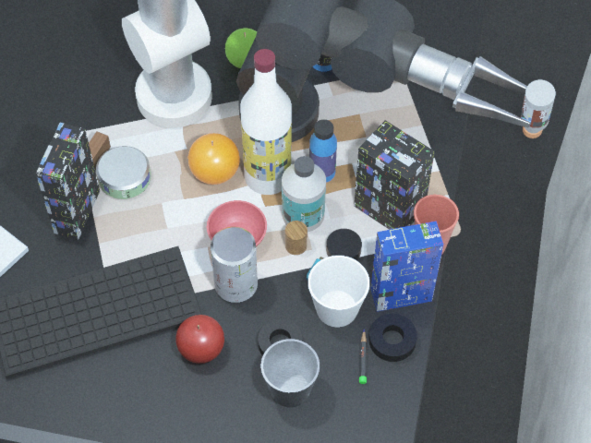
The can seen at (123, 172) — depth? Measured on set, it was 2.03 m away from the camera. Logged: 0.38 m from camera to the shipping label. 2.03 m
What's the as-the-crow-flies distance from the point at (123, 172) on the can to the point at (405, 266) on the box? 0.5 m
